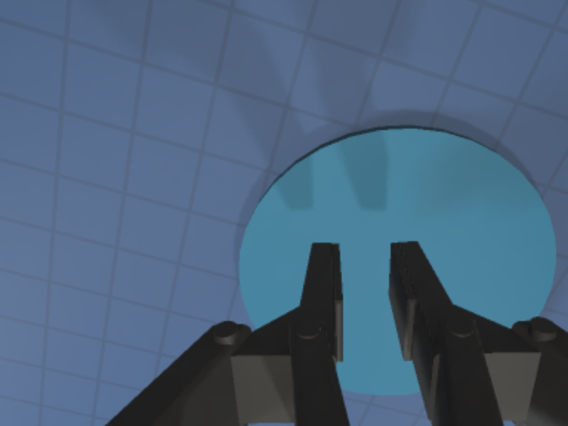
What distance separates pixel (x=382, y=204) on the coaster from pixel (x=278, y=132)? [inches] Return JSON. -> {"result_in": 1.5}
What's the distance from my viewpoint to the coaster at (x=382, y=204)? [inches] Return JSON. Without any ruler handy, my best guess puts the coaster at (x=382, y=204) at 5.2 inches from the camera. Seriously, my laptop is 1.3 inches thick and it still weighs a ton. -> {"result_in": 4.9}
